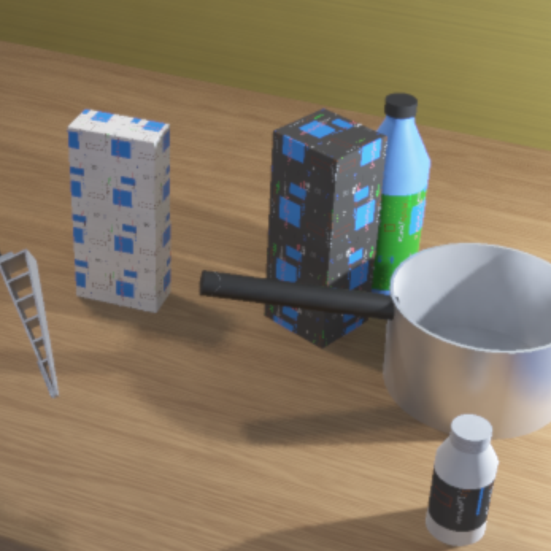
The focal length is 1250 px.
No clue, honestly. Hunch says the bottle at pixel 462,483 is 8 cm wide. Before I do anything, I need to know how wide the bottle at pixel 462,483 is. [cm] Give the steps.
Depth ≈ 93.9 cm
Edge pixels: (432, 474), (493, 485)
Apparent span = √((493 − 432)² + (485 − 474)²) = 62 px
Real span = depth × apparent span / focal length = 93.9 × 62 / 1250 = 4.7 cm
